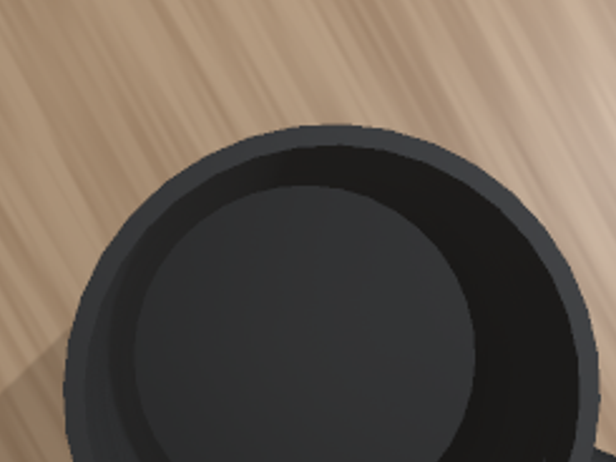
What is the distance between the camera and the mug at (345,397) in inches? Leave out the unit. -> 9.7
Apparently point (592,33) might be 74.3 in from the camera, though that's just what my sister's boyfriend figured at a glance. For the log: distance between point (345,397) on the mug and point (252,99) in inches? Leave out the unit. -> 2.6
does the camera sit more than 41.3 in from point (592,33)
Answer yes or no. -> no
